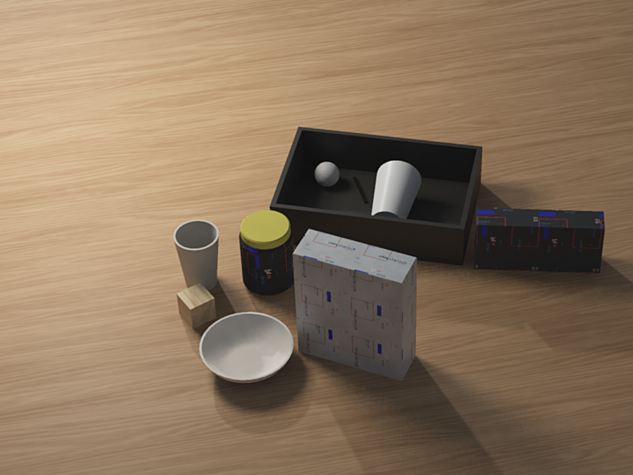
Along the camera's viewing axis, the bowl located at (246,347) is 2.31 m out.
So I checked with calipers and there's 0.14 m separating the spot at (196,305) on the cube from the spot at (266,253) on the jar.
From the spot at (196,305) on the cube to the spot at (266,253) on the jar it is 0.14 m.
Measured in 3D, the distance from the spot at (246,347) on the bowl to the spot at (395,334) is 0.26 m.
